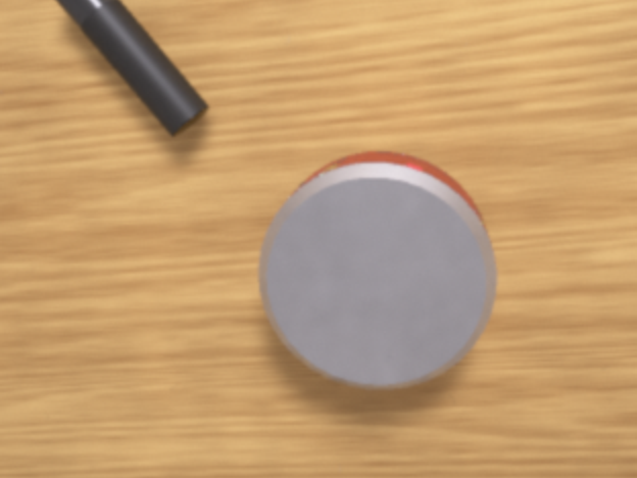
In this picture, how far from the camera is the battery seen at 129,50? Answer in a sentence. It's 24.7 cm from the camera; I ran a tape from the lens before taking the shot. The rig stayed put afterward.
That's given as 24.7 cm.
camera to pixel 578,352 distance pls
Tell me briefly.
27.1 cm.
